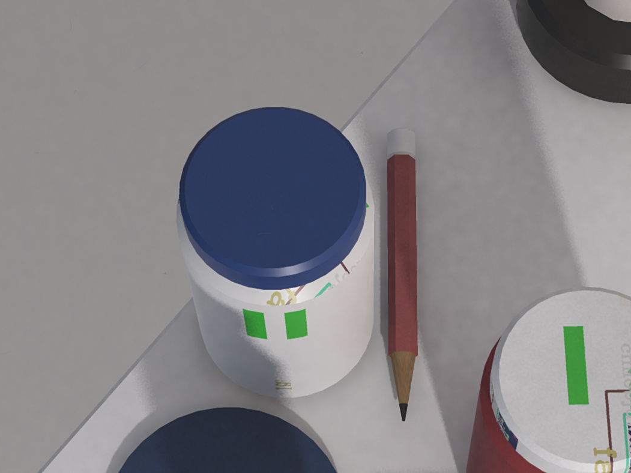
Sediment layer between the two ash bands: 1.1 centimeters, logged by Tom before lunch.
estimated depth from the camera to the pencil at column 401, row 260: 69.2 centimeters.
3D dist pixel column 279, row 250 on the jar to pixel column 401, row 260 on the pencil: 12.2 centimeters.
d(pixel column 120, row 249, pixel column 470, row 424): 102 centimeters.
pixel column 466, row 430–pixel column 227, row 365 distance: 9 centimeters.
